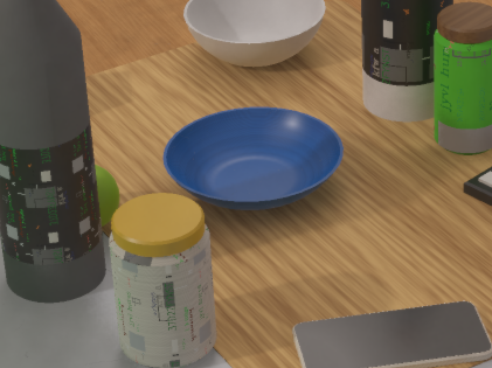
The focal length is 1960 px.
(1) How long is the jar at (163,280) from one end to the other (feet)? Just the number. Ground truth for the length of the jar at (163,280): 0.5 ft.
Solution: 0.5
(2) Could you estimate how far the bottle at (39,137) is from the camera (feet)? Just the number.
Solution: 5.6
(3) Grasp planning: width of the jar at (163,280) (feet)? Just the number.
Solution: 0.3
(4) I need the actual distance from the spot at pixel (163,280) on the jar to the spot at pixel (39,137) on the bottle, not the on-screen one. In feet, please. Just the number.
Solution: 0.6
